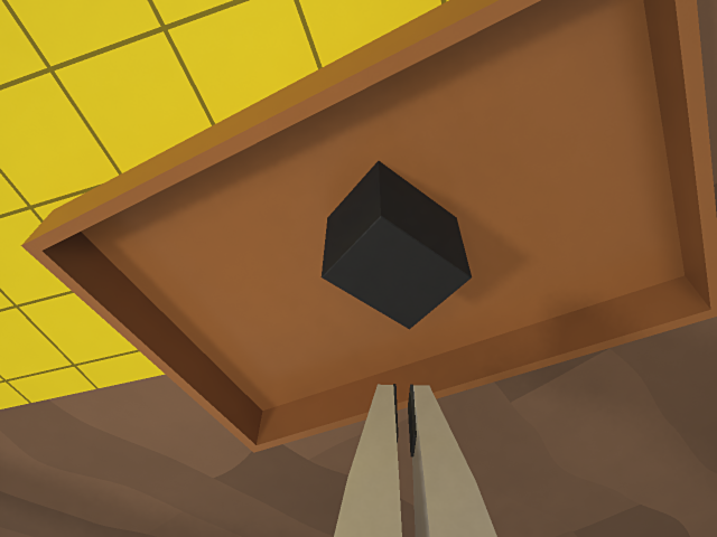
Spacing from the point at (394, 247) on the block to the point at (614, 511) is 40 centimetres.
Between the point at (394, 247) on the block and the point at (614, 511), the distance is 40 centimetres.
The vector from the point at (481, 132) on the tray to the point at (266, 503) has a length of 38.1 centimetres.
